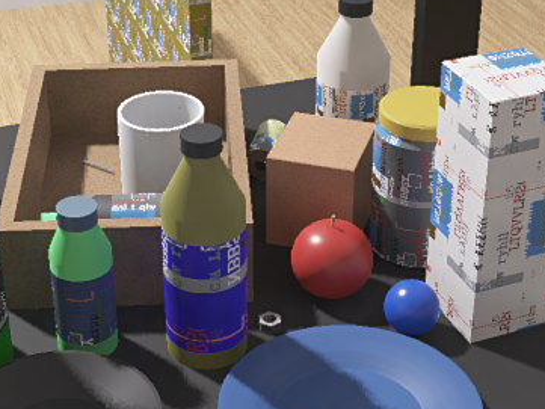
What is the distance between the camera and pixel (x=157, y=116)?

1.151 m

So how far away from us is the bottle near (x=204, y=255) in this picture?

0.9 m

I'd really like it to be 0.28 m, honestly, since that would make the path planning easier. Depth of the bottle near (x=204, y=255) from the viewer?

0.9 m

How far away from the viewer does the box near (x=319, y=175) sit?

1.049 m

